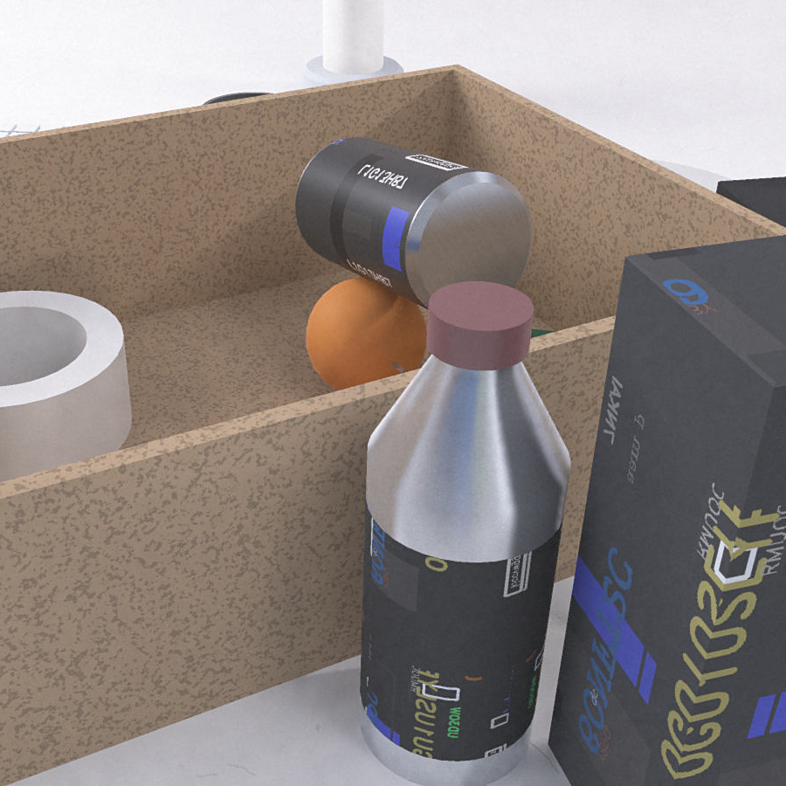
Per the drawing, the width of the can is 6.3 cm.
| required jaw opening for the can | 6.3 cm. |
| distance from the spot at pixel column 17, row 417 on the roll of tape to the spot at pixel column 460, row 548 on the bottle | 24.7 cm. |
